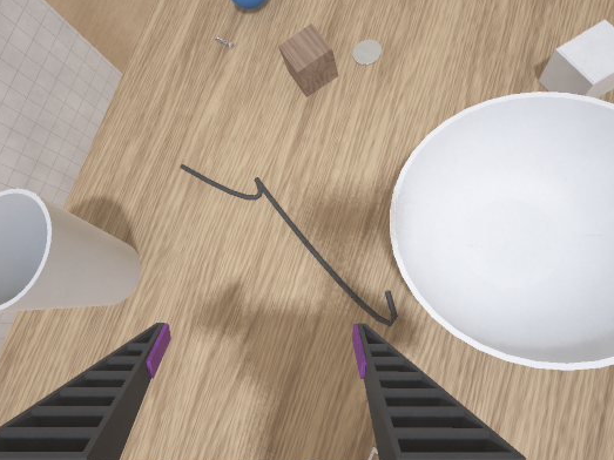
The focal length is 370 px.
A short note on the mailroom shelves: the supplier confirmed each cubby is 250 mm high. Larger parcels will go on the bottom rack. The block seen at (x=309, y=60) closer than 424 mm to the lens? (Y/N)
Y
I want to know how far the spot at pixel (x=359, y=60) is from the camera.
304 mm
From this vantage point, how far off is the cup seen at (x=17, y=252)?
259 mm
